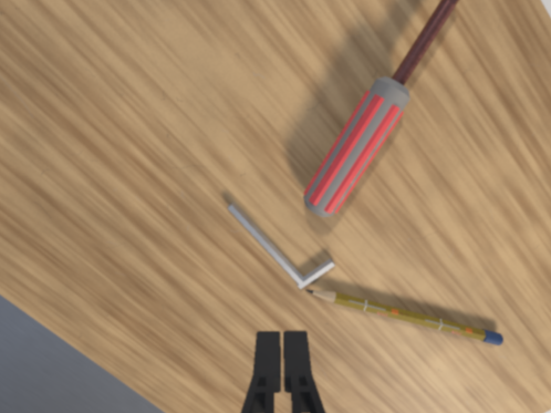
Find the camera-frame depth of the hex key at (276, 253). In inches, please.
The camera is 8.8 inches from the hex key at (276, 253).
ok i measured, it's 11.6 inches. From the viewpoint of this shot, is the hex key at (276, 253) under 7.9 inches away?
No.
